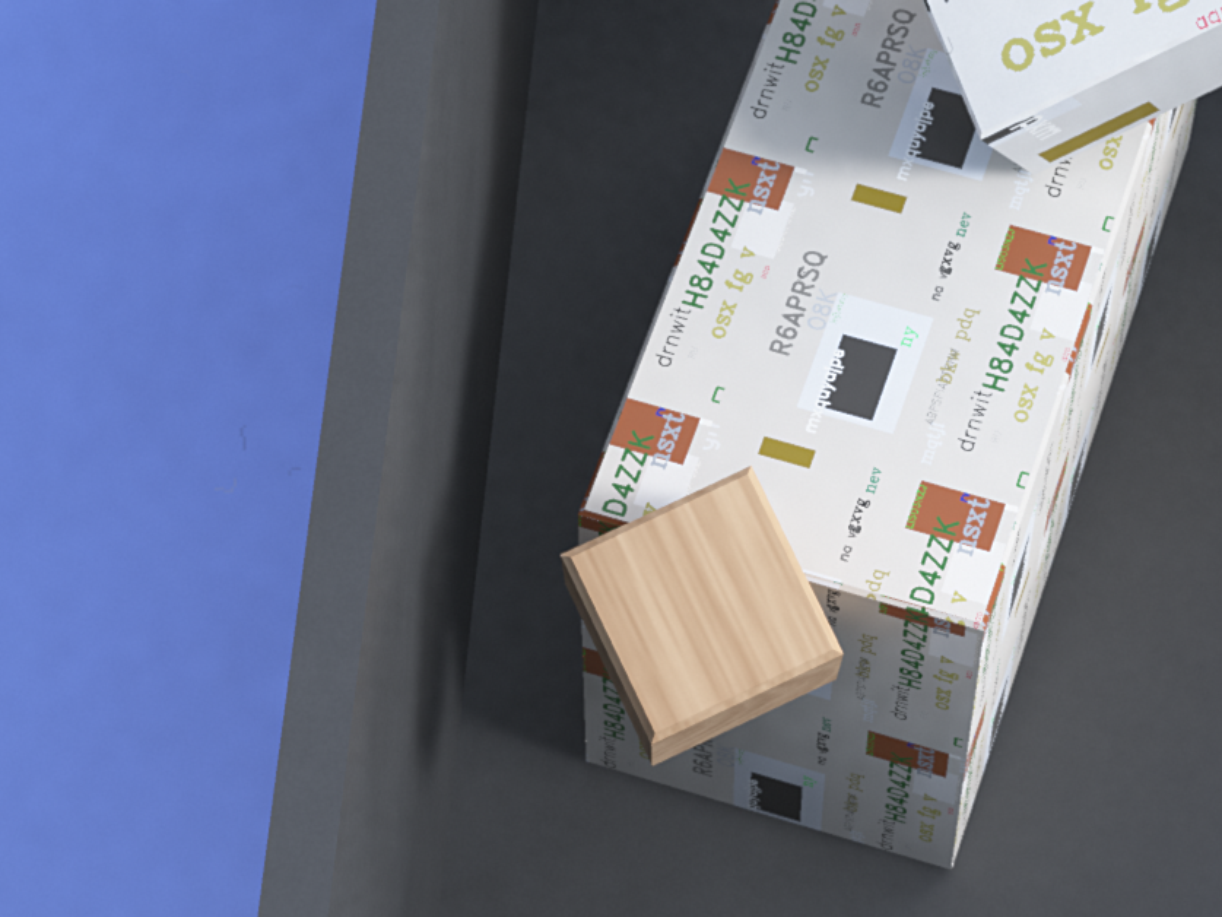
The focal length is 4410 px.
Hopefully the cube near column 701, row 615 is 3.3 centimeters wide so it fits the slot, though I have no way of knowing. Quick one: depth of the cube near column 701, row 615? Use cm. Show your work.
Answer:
True size ≈ 3.3 cm
Edge pixels: (604, 662), (800, 568)
Size in the image = √((800 - 604)² + (662 - 568)²) = 217 px
Distance from the camera = focal length × true size / size in the image = 4410 × 3.3 / 217 = 67.1 cm
